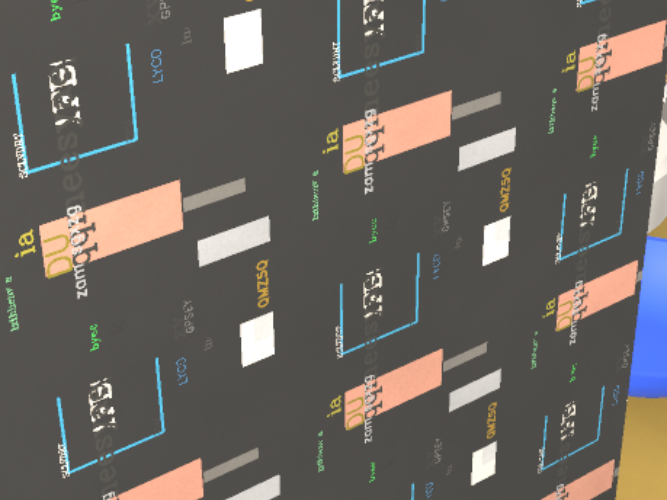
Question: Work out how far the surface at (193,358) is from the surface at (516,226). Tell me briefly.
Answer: Around 10.2 cm.

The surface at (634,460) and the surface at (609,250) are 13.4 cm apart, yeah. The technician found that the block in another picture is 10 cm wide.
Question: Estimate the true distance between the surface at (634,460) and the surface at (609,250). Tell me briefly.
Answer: Based on your figure, 13.4 cm.

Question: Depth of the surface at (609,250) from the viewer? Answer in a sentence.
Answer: It's 40.1 cm away.

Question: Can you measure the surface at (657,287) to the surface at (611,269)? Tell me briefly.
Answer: 19 cm

